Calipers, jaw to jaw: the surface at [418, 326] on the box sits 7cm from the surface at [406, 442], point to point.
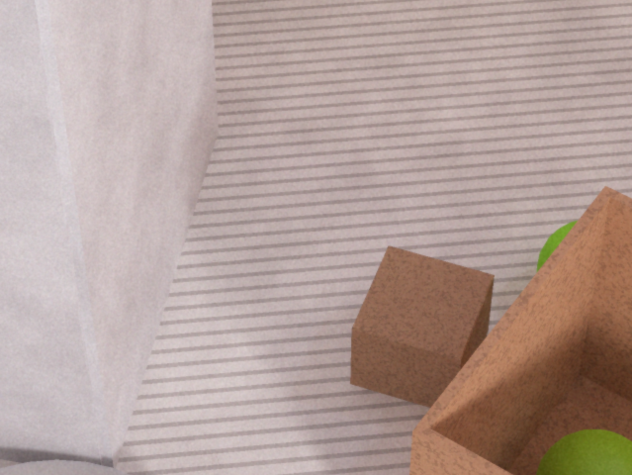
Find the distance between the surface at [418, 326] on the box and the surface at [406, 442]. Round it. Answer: 7cm
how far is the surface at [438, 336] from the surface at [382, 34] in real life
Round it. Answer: Approx. 31cm
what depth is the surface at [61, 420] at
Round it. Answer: Approx. 108cm
